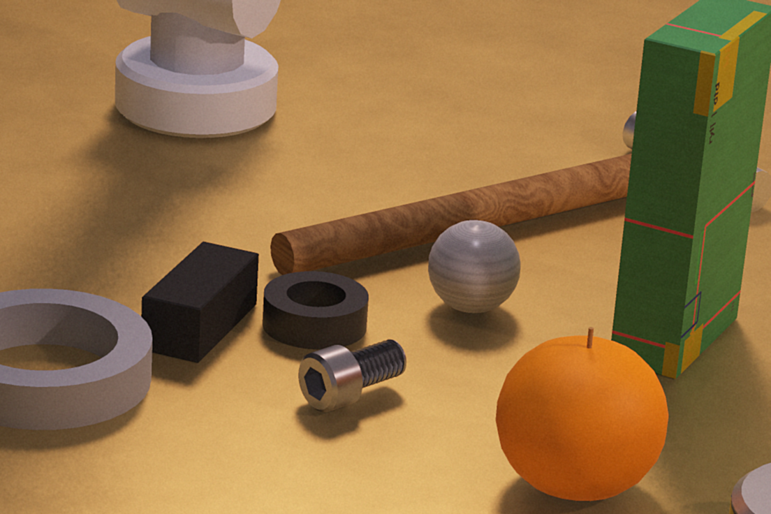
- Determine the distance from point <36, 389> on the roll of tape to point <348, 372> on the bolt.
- ~0.5 ft.
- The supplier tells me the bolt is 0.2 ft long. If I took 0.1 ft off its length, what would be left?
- 0.1 ft.
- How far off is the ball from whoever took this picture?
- ~4.9 ft.
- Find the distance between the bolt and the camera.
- ~4.6 ft.
